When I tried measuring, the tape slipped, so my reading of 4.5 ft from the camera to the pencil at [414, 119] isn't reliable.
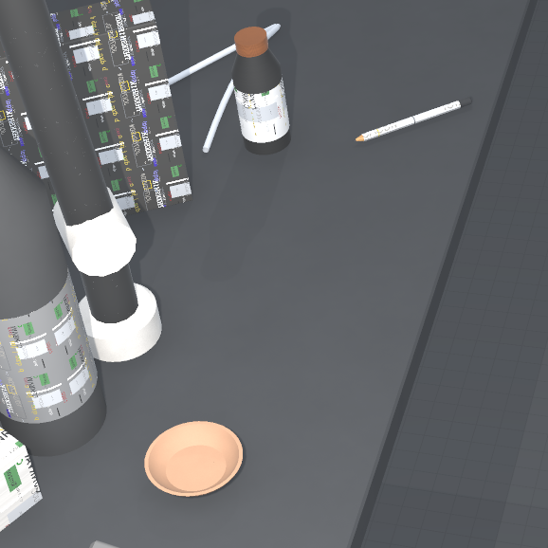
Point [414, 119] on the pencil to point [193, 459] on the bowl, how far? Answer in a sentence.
A string stretched from point [414, 119] on the pencil to point [193, 459] on the bowl would measure 1.5 ft.
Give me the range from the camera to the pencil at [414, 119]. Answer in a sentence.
The camera depth at the pencil at [414, 119] is 5.2 ft.
